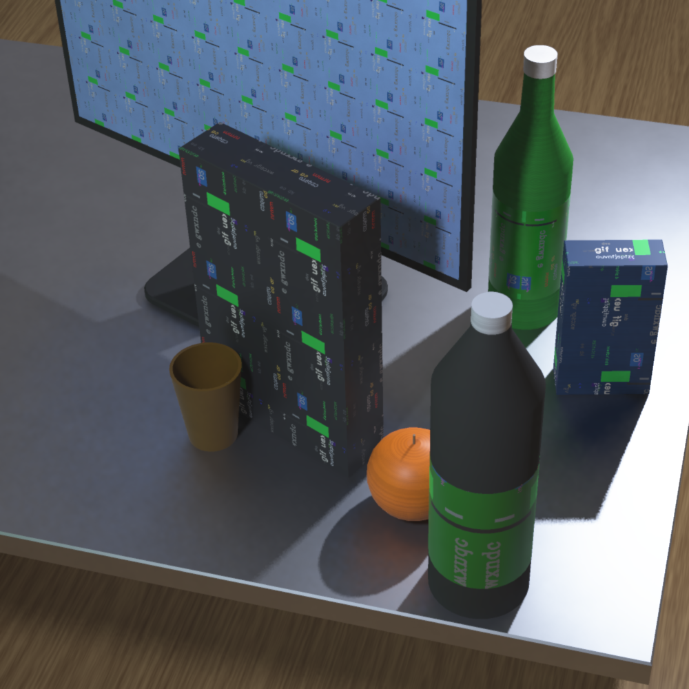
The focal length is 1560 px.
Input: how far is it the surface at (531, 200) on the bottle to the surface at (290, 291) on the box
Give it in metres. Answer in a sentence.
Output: It's about 0.28 meters.
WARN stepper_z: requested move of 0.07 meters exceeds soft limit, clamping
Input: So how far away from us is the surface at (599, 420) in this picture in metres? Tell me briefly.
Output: Roughly 1.49 meters from the viewpoint.
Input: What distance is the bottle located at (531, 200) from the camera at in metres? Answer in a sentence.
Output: The depth is 1.48 meters.
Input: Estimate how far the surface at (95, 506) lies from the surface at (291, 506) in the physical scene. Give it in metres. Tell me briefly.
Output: Approximately 0.18 meters.
